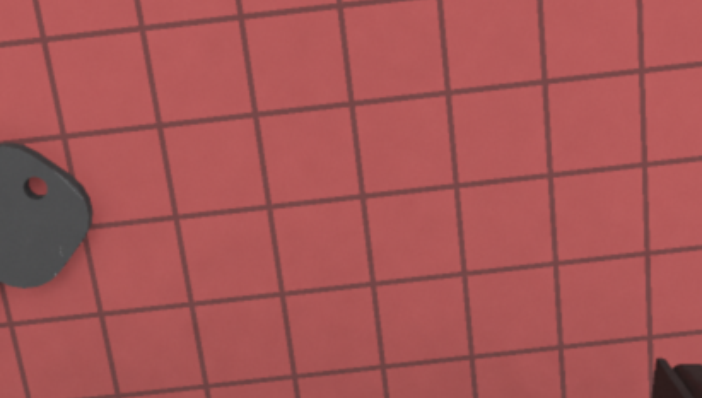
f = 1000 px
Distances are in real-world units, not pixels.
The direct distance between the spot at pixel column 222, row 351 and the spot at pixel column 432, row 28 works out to 3 in.
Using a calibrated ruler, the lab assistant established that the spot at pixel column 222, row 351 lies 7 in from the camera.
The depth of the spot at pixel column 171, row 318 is 7 in.
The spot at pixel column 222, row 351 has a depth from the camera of 7 in.
